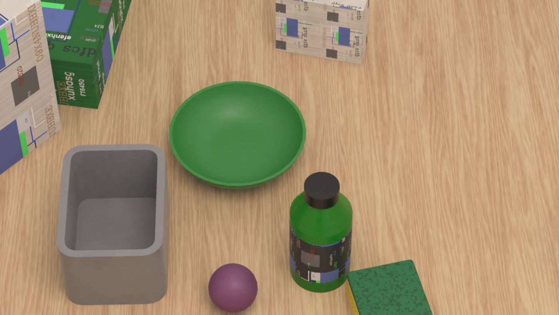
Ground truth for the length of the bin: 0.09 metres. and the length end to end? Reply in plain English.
0.09 metres, going by the figure you gave.
